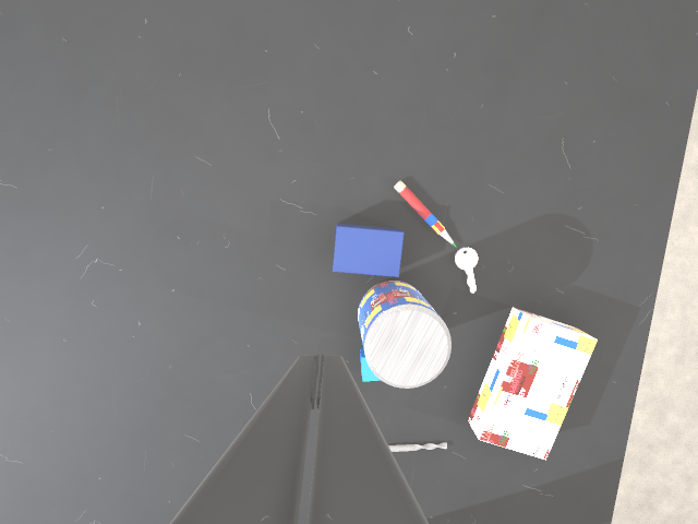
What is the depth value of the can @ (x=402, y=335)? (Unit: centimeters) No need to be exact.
About 38 cm

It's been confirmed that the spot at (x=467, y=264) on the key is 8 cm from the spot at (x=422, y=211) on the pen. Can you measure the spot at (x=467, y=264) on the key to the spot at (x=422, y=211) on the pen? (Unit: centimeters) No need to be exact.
8 cm

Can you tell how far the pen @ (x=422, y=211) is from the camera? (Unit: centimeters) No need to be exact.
About 49 cm

